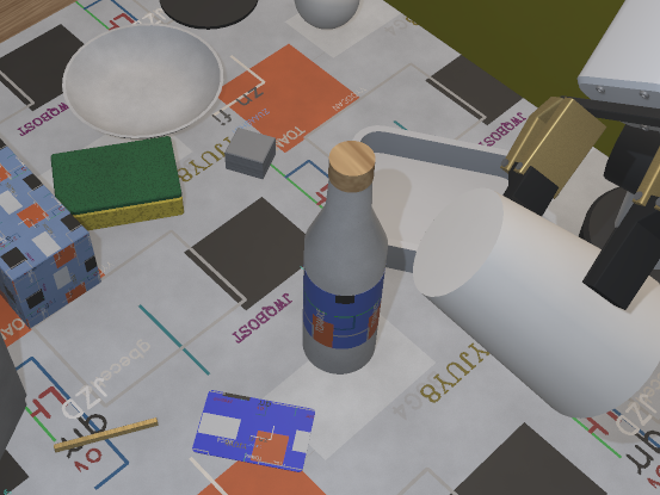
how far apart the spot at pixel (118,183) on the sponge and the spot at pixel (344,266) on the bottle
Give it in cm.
27.6
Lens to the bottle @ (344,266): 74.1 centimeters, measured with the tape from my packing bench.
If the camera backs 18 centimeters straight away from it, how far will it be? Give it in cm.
92.1
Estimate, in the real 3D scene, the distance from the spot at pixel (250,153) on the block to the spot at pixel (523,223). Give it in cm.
49.6
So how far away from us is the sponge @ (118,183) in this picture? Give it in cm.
92.6
